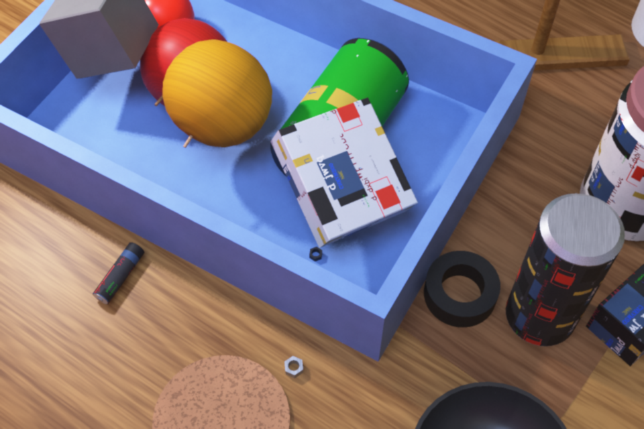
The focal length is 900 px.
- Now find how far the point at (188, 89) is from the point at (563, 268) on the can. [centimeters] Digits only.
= 28.9
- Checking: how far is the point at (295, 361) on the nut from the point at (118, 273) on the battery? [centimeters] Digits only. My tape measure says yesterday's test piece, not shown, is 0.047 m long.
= 15.2
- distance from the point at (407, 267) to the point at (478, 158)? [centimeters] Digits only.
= 10.7
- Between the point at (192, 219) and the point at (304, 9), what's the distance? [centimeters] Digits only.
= 25.5
